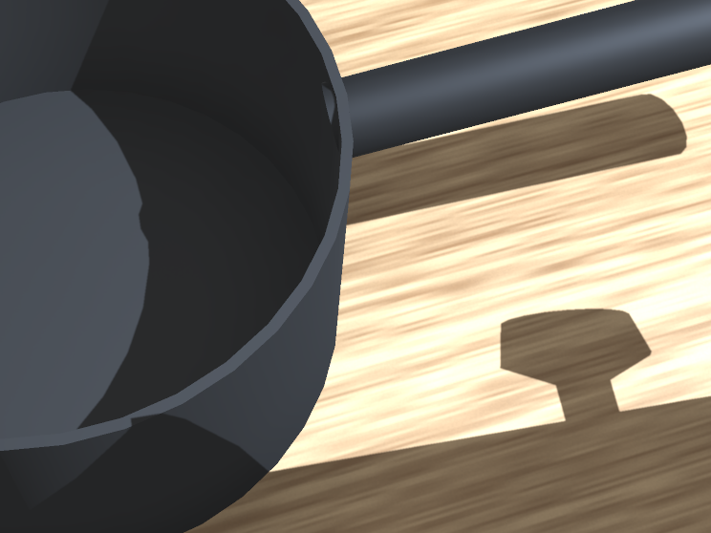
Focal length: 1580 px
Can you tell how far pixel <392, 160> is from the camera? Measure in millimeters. Maybe 521 mm.
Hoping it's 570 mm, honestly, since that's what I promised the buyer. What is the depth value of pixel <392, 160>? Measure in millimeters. Maybe 521 mm.
